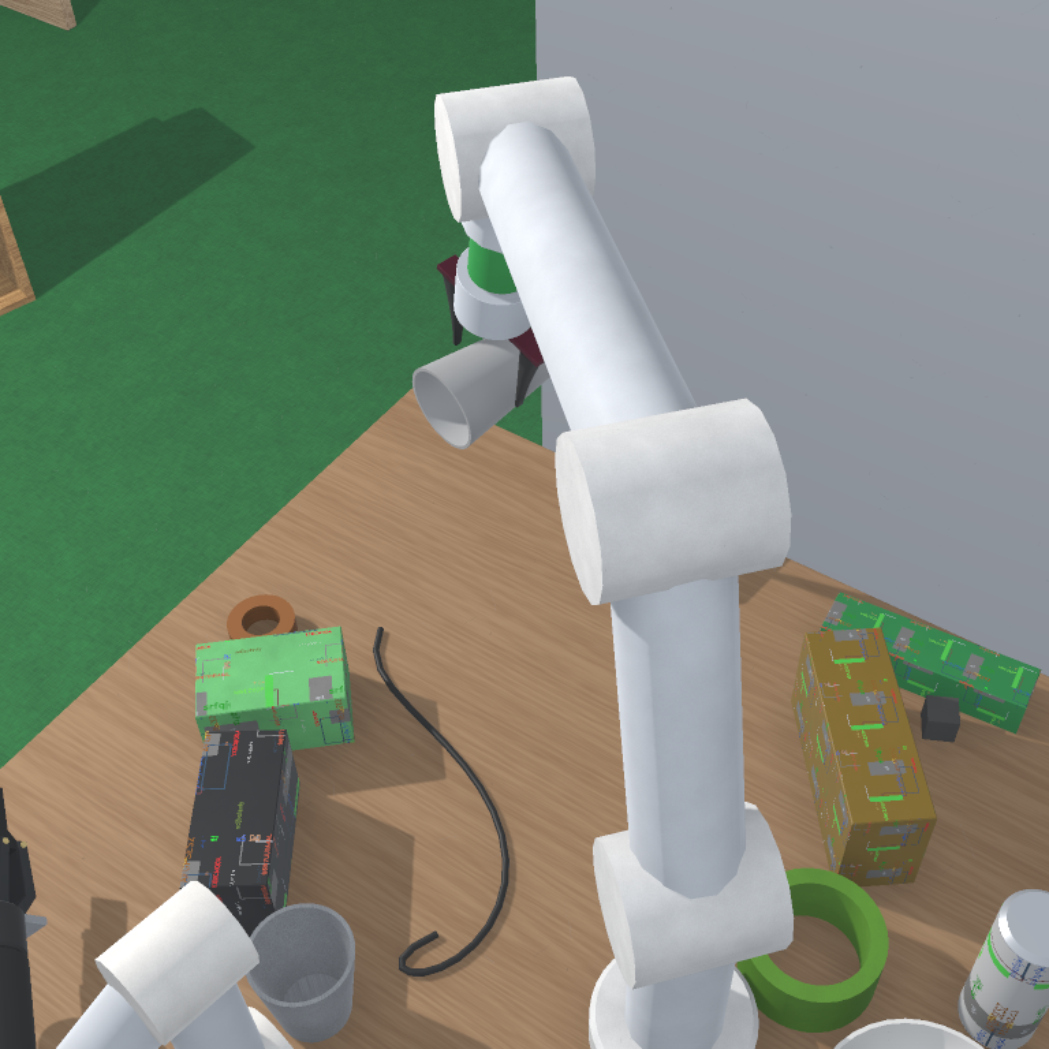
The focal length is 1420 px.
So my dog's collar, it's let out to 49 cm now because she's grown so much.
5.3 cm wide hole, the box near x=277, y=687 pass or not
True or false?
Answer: False.
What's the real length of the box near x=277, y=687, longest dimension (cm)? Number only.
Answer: 11.6
